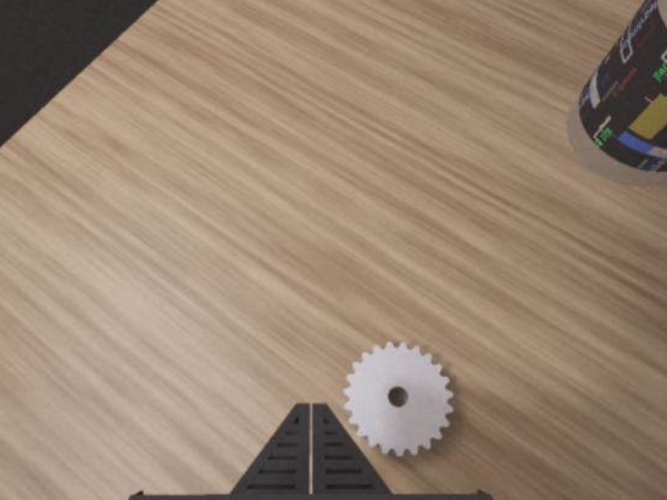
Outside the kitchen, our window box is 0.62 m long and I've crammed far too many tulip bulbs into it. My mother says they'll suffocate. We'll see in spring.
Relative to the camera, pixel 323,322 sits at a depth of 0.227 m.
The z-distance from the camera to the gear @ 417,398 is 0.204 m.
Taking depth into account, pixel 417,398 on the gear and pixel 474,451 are 0.034 m apart.
